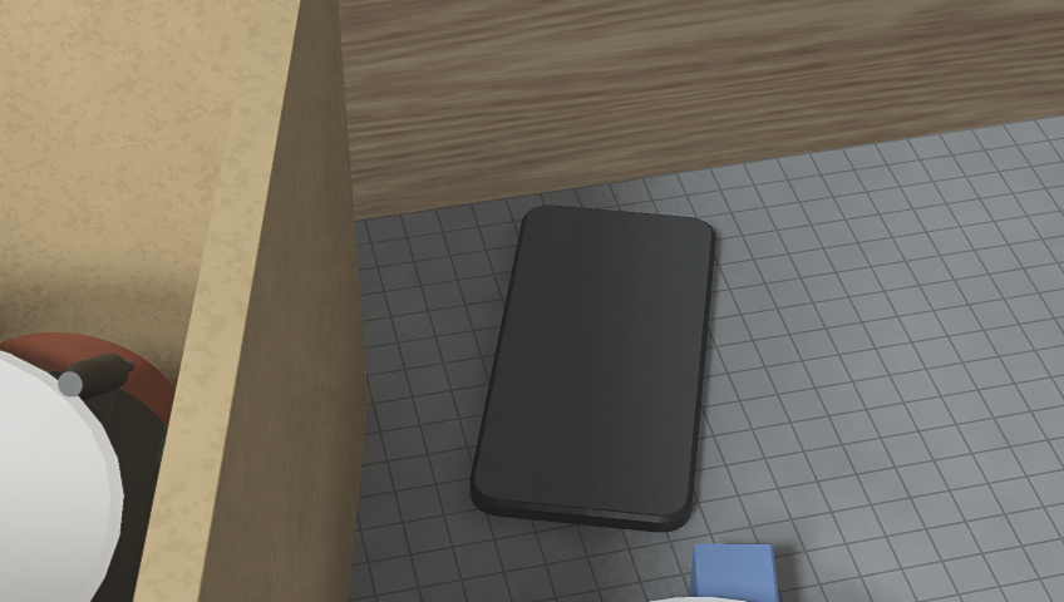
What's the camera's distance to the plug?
49.6cm

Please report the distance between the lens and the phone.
68.8cm

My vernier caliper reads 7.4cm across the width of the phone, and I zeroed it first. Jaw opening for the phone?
7.4cm

